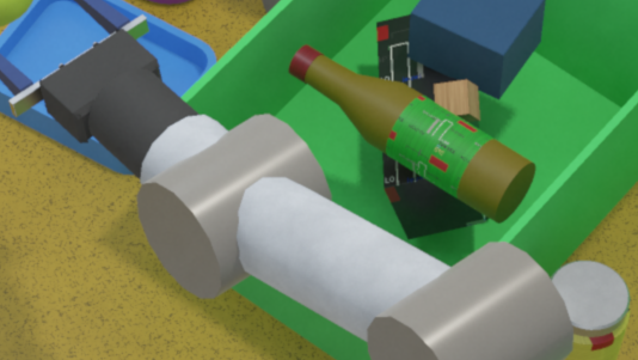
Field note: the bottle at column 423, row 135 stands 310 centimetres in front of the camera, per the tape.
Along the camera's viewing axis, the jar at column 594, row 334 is 306 centimetres out.
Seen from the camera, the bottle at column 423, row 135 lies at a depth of 310 centimetres.
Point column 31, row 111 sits 325 centimetres from the camera.
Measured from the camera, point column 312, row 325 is 315 centimetres away.
